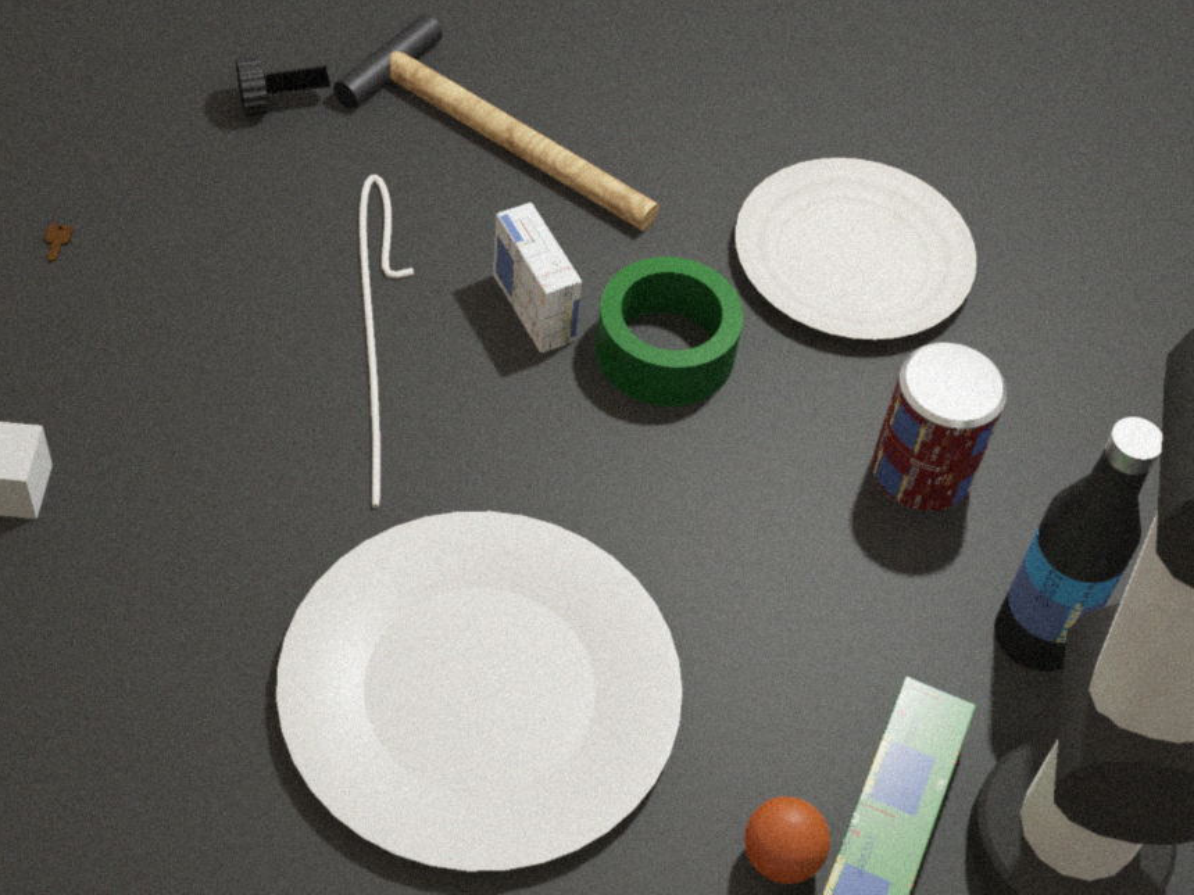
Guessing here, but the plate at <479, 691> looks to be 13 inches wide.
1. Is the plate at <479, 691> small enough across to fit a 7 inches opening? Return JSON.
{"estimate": false}
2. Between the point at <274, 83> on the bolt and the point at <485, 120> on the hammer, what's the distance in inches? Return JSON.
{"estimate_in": 7}
